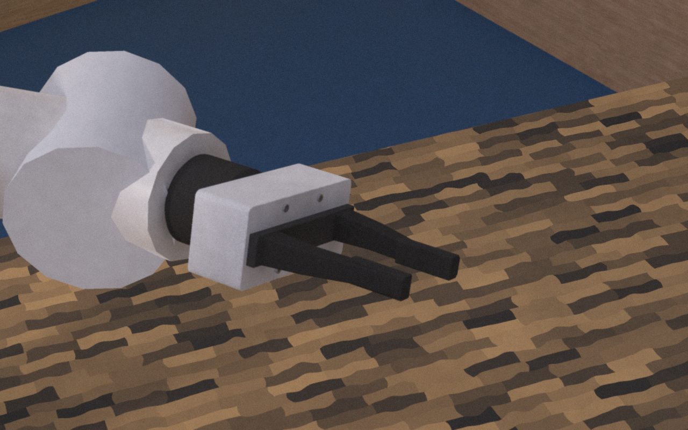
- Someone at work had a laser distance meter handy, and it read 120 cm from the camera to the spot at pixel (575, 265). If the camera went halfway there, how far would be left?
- 60 cm.
